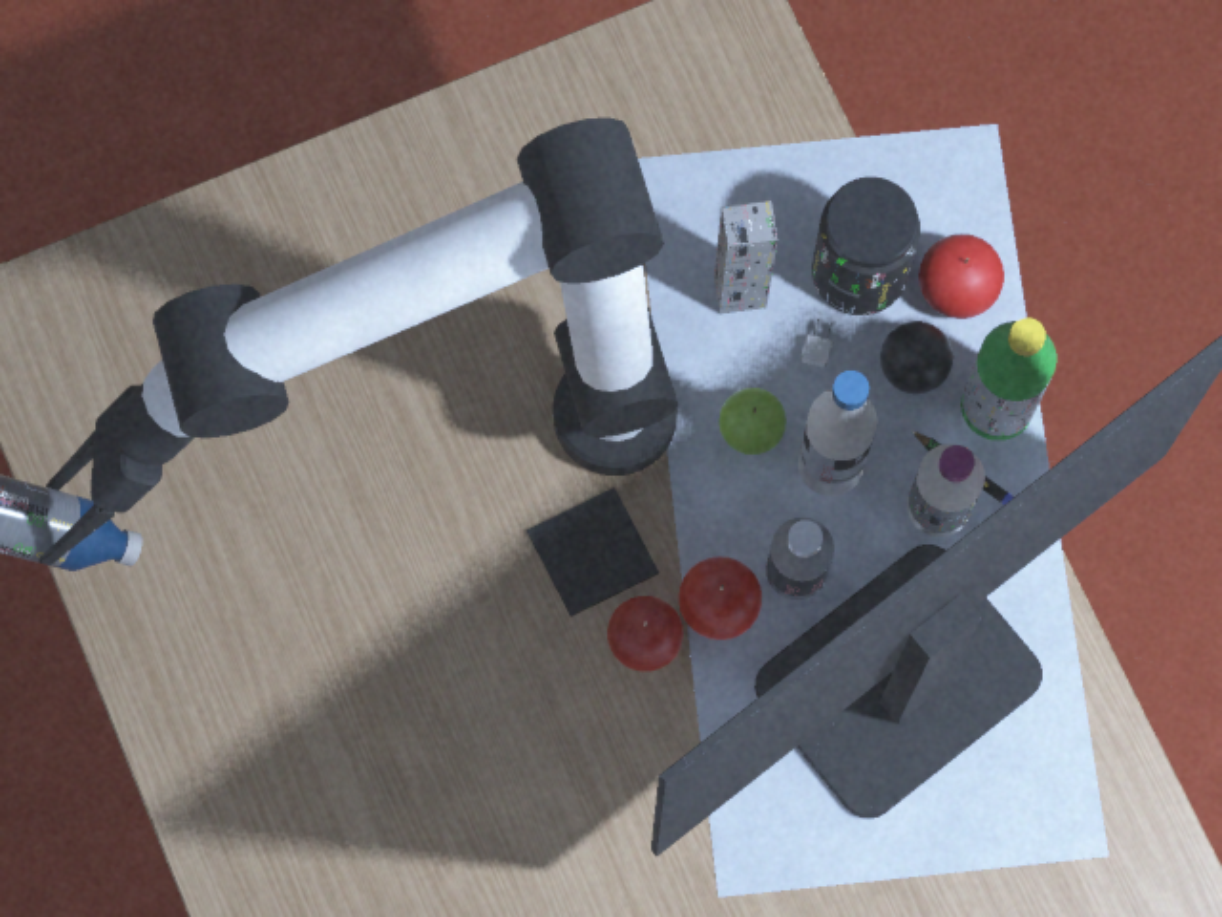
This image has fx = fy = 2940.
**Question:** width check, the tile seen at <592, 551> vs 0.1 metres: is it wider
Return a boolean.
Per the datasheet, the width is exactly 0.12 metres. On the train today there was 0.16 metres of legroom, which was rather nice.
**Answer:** True

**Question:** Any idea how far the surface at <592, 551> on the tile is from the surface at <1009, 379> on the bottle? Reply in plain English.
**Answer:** In the real scene, the surface at <592, 551> on the tile and the surface at <1009, 379> on the bottle are separated by 0.54 metres, point to point.

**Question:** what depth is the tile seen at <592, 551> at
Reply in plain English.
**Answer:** The tile seen at <592, 551> has a depth from the camera of 3.54 metres.

